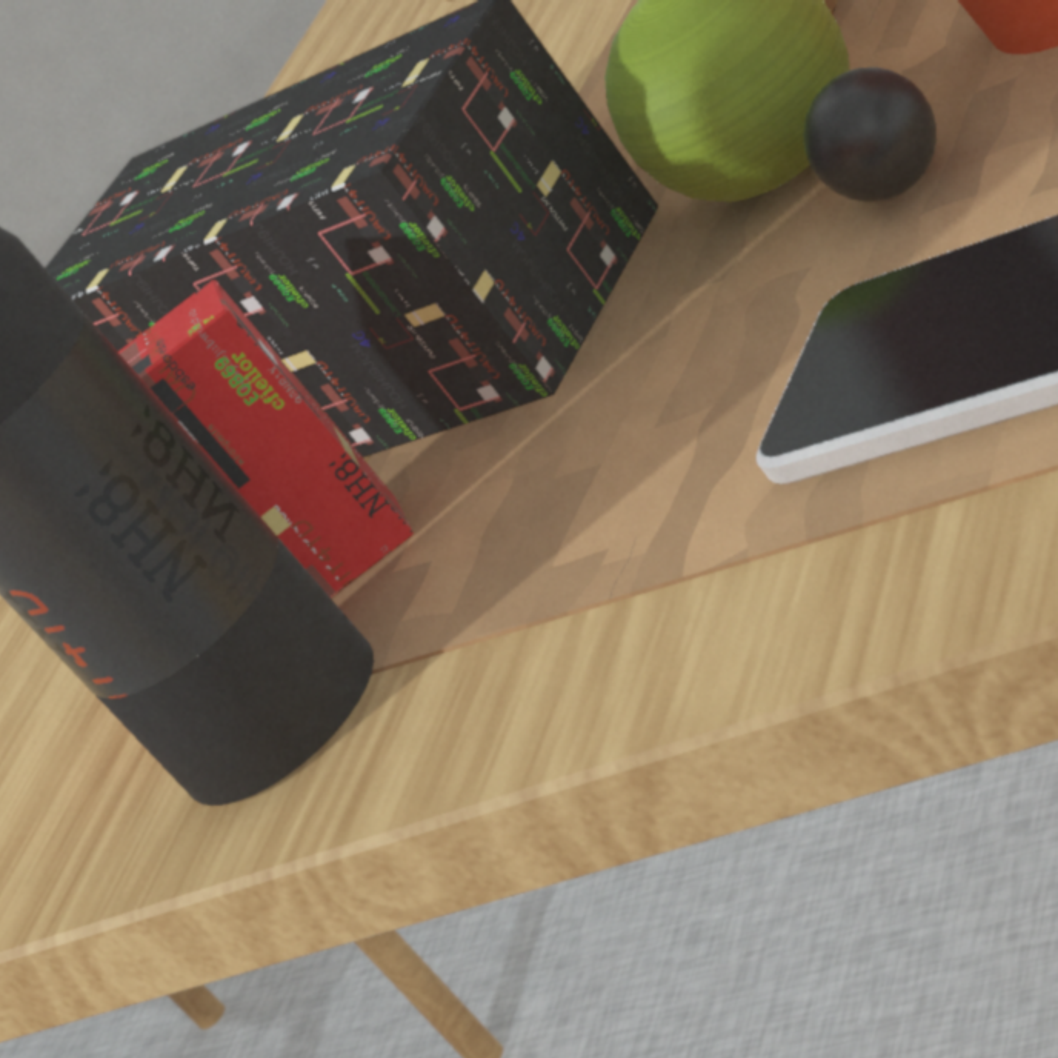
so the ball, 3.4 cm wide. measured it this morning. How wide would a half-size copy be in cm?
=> 1.7 cm.
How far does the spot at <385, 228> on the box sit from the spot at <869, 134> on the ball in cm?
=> 13.2 cm.
